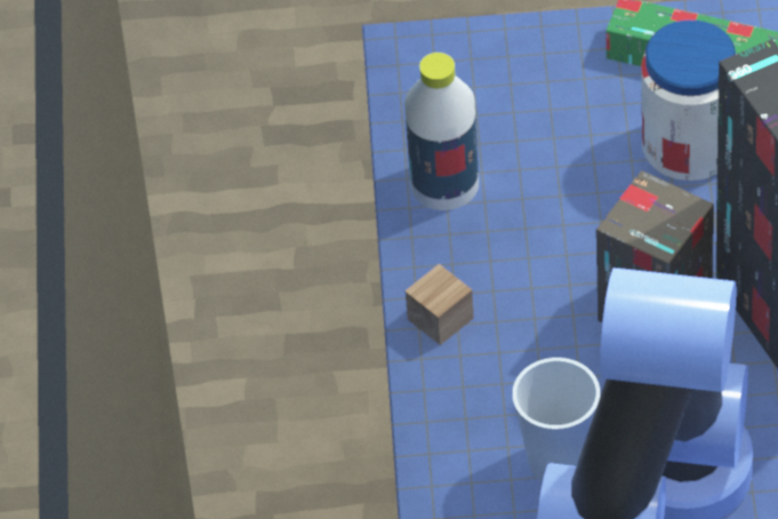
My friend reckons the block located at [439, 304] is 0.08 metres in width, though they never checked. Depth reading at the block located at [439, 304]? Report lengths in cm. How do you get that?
True span ≈ 5.6 cm
Opposite edges: (415, 324), (464, 284)
Span in pixels = √((464 - 415)² + (324 - 284)²) = 63 px
Focal length ≈ 4270 px
Depth = focal length · true span / span in pixels = 4270 · 5.6 / 63 = 379.6 cm
